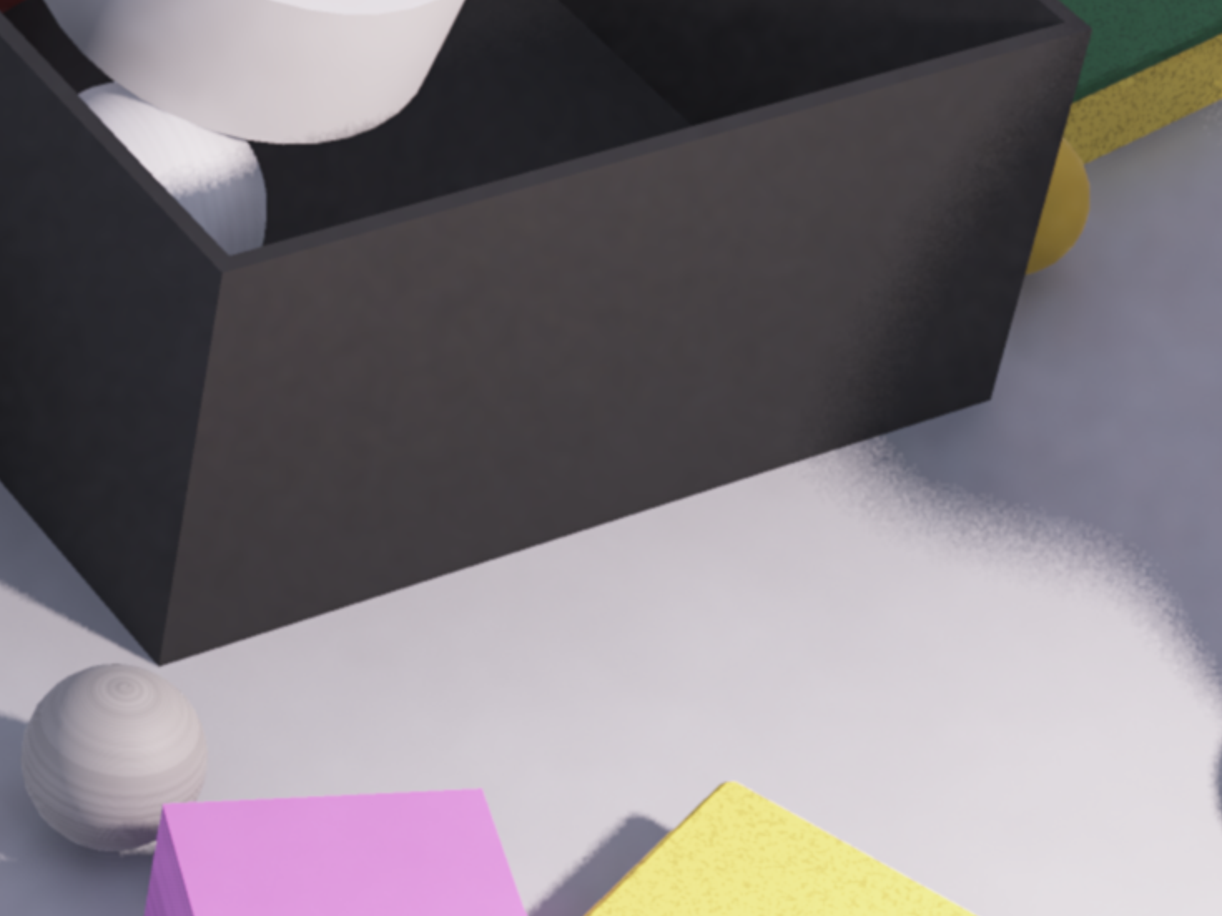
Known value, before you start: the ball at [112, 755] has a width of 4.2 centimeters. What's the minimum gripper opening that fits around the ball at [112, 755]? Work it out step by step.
Real size ~ 4.2 cm, as given
There's nothing to calculate: the width is 4.2 cm.
